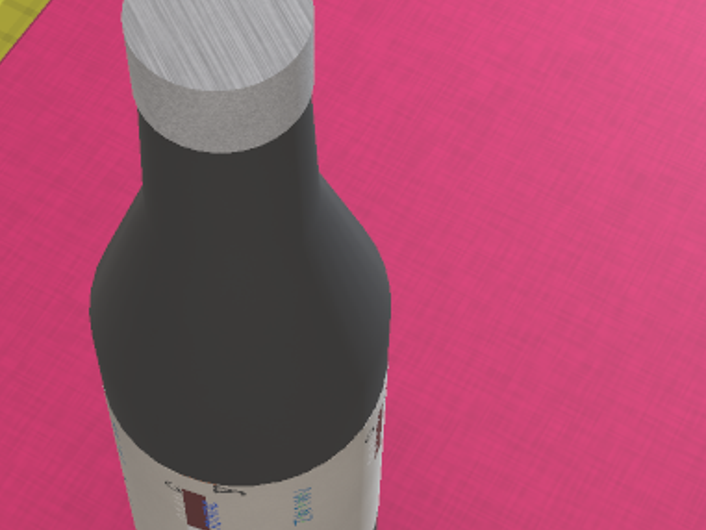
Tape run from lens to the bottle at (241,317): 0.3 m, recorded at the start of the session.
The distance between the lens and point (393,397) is 0.46 m.
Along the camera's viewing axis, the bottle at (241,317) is 0.3 m out.
